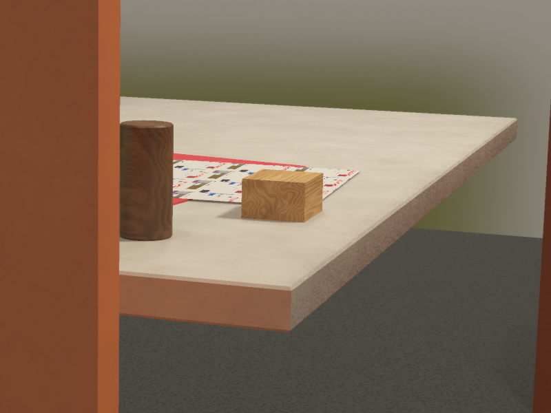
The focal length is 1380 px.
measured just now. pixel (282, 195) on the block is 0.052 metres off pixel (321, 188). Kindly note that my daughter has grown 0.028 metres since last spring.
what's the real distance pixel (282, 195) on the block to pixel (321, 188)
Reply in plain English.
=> Straight line: 0.052 metres.
